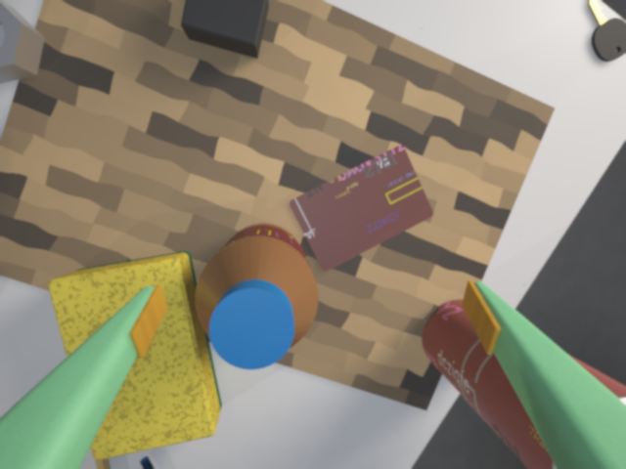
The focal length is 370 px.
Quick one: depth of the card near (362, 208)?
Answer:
0.249 m
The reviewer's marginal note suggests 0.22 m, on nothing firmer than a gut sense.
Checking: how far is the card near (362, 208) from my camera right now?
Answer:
0.249 m
